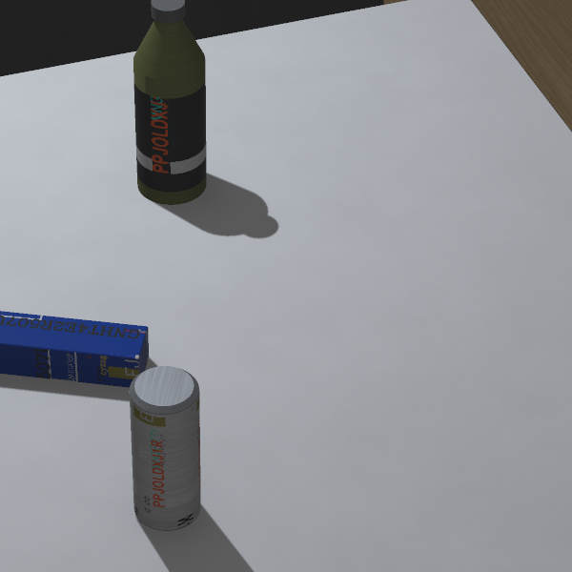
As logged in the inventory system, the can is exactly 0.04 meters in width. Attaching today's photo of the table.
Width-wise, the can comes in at 0.04 meters.
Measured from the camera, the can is 1.3 meters away.
